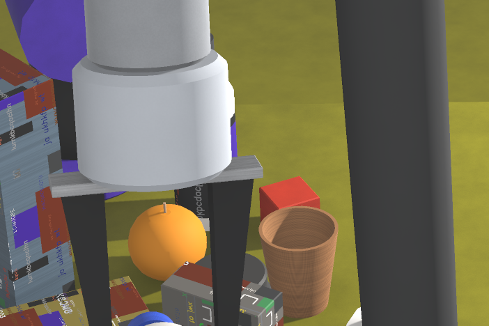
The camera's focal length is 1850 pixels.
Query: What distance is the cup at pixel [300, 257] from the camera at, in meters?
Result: 1.6 metres
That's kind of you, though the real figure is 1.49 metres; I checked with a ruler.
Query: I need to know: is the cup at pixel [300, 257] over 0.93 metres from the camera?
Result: yes
